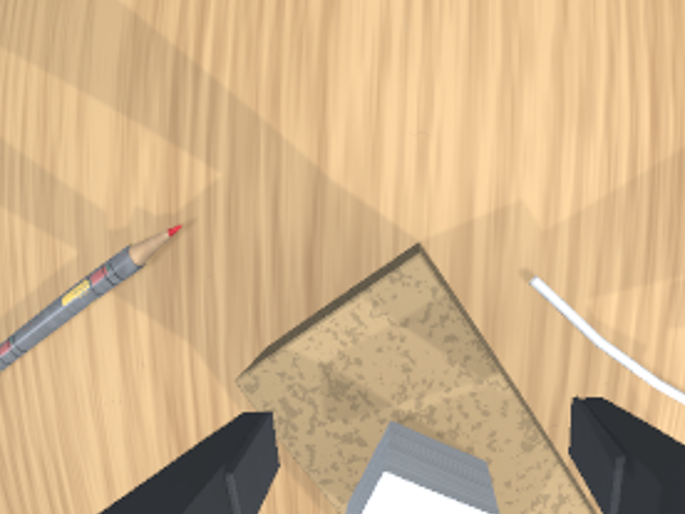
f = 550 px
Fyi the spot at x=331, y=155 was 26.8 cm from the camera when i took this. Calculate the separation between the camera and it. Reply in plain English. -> Along the camera's viewing axis, the spot at x=331, y=155 is 26.8 cm out.
